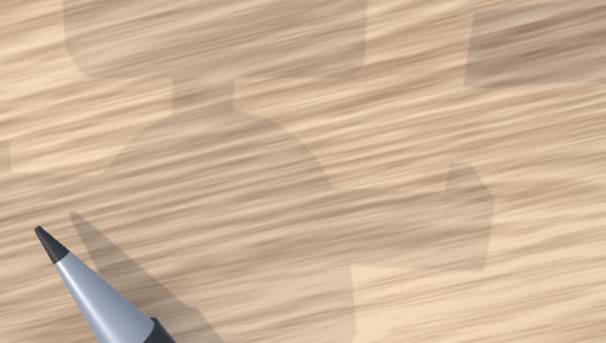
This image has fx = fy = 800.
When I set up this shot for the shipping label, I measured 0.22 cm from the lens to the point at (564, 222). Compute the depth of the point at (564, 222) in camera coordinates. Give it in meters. I think there's been a mix-up: it looks like 0.218 m, not 0.22 cm.
